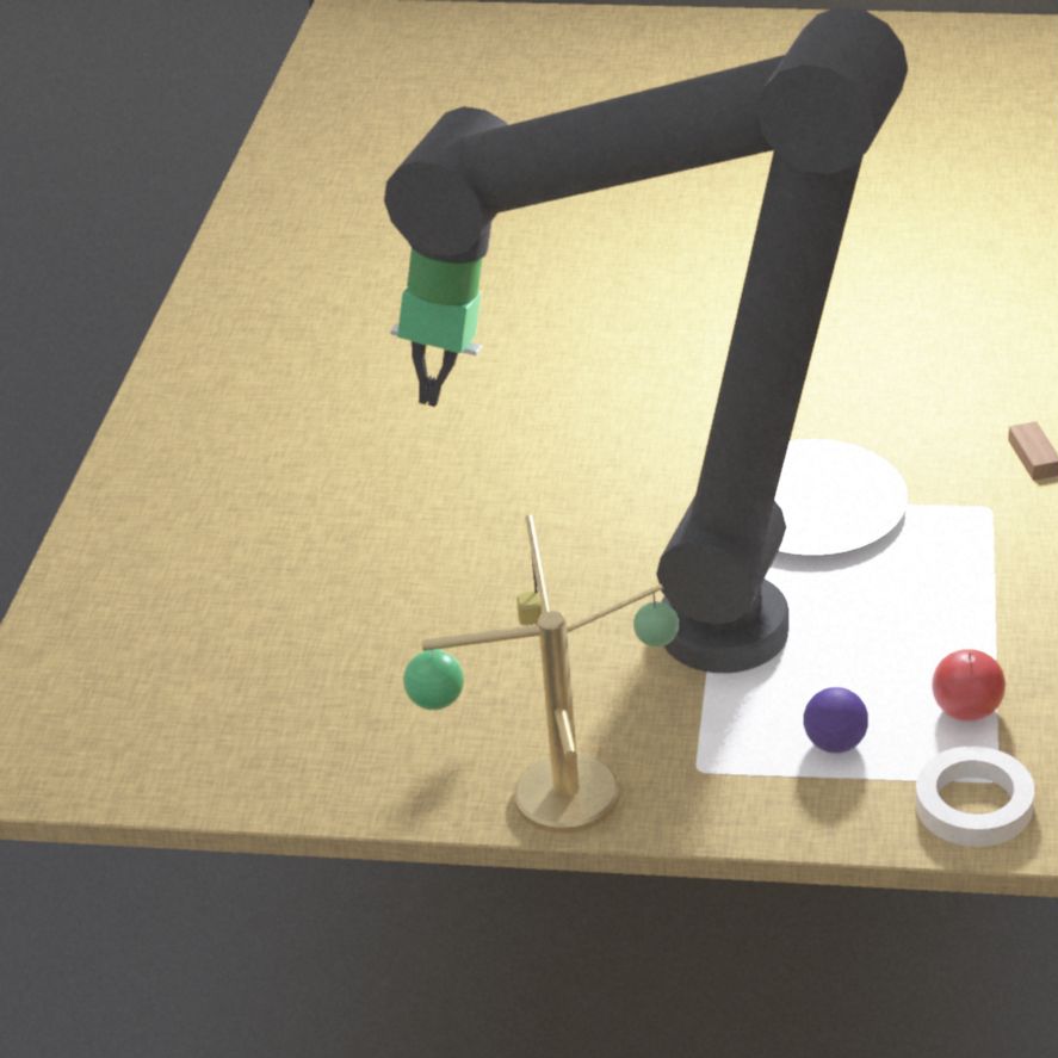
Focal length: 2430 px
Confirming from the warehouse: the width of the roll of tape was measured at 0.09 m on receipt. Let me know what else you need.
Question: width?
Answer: 0.09 m.

